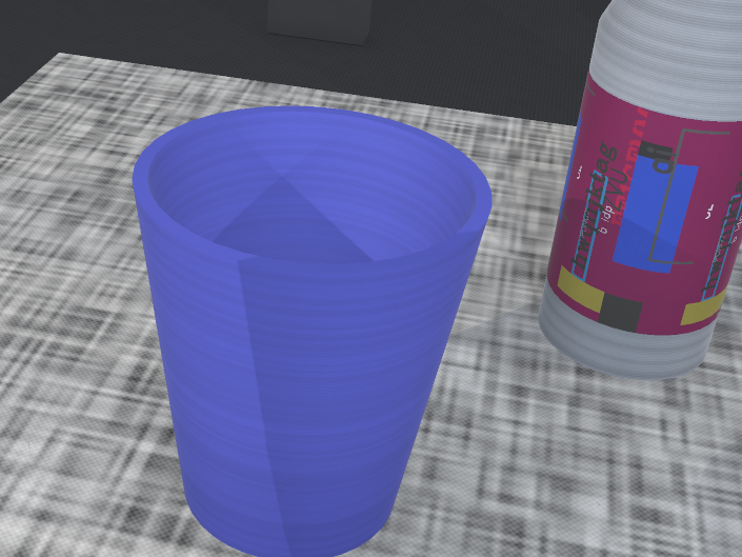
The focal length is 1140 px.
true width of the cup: 6 cm
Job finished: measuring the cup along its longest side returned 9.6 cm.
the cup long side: 9.6 cm
